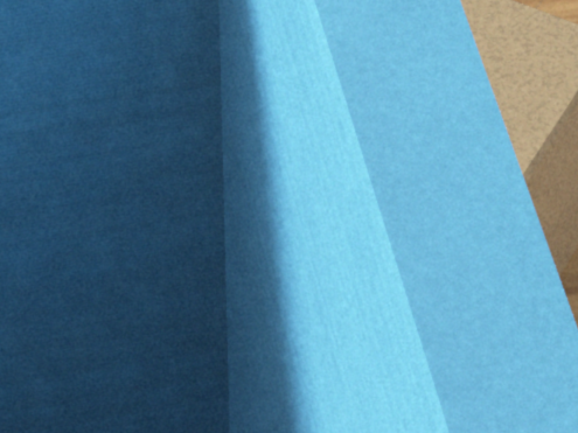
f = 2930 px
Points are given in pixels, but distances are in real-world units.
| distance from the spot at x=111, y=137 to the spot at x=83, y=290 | 2.6 centimetres. |
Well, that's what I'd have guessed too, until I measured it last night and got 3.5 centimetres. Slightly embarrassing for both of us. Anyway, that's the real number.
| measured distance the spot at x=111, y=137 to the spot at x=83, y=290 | 3.5 centimetres. |
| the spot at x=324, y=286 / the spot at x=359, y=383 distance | 1.9 centimetres. |
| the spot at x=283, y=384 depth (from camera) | 42 centimetres. |
